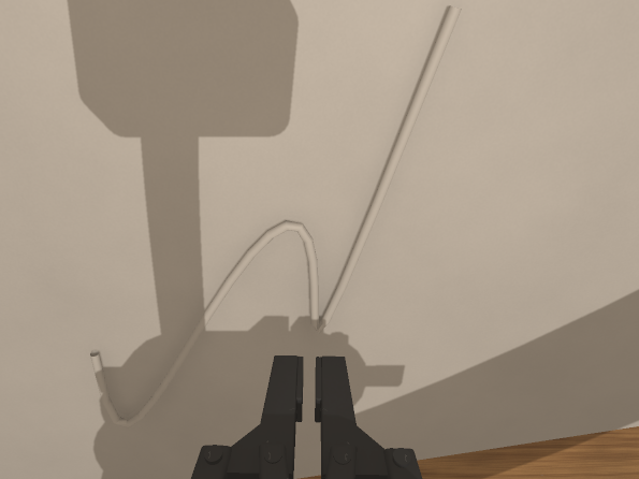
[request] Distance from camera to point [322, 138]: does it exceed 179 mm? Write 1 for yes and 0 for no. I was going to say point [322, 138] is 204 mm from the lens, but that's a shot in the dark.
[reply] 0
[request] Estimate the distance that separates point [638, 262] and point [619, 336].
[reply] 38 mm
